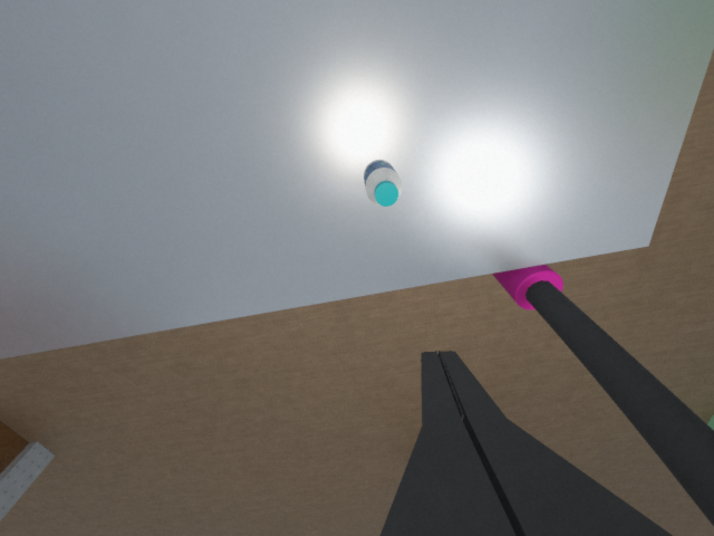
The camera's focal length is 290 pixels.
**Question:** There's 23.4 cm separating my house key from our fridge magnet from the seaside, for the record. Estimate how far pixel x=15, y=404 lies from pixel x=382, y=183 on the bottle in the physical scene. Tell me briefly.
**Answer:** Roughly 259.3 cm.

